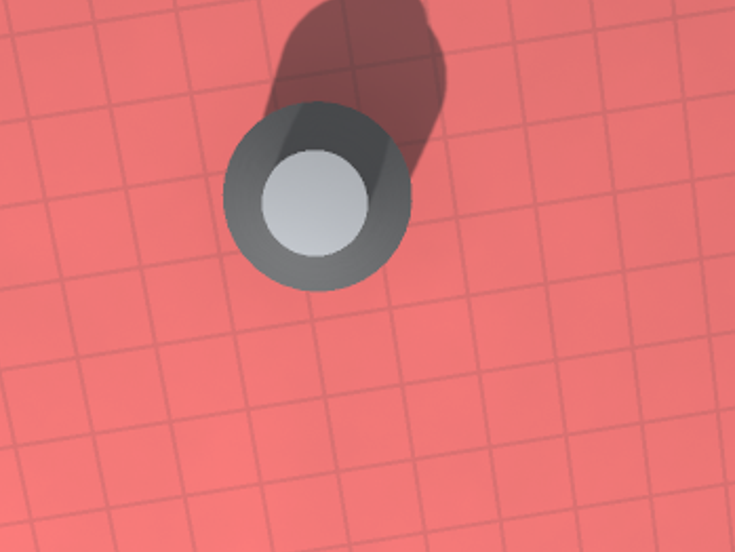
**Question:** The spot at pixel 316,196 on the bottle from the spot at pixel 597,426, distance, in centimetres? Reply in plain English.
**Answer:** I'd say 19.7 centimeters.

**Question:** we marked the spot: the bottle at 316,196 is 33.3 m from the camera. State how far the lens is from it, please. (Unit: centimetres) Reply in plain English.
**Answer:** About 33.3 centimeters, going by the photo. Is 33.3 m a typo?

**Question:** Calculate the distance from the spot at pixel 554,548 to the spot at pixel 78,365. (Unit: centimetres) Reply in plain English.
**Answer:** 20.9 centimeters or so.

